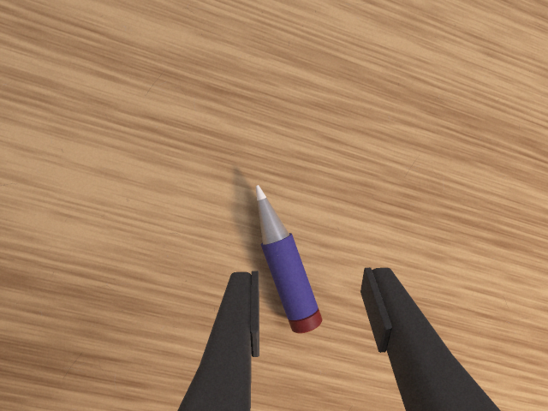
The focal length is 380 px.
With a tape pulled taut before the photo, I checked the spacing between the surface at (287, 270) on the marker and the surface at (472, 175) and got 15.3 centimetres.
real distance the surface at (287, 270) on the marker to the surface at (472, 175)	15.3 centimetres
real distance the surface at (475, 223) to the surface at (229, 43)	21.2 centimetres
